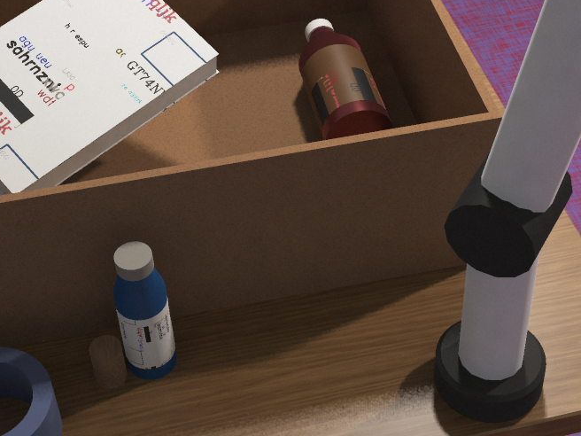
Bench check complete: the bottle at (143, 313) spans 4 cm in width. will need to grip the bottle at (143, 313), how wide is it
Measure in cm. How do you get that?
Physical span = 4.0 cm (your figure)
No estimate is needed, so the answer is 4.0 cm.
